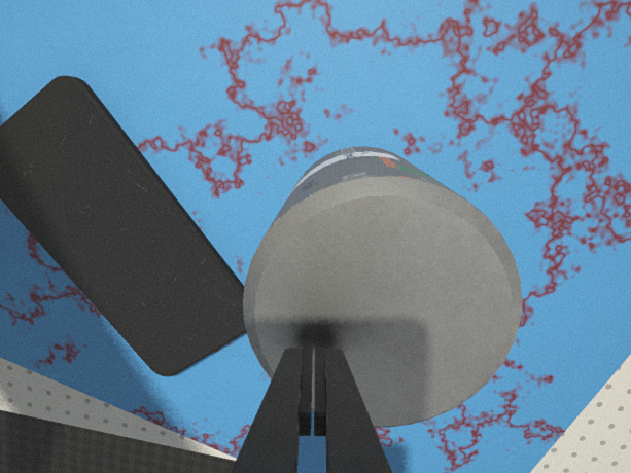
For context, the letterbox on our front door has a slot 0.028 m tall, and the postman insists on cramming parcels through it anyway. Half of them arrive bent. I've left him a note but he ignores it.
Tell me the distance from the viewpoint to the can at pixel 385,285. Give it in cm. 10.2
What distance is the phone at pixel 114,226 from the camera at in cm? 21
